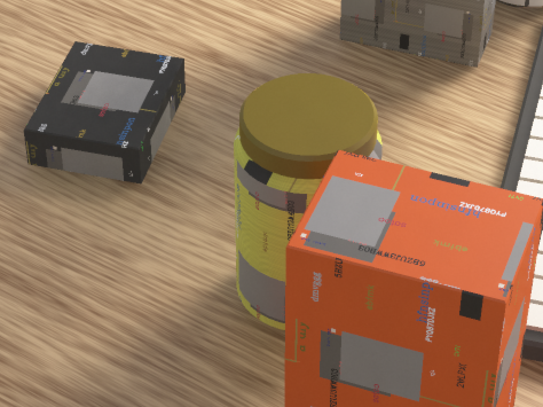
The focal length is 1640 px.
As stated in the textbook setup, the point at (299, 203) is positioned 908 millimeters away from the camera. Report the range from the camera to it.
908 millimeters
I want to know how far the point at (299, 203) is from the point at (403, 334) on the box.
approximately 154 millimeters
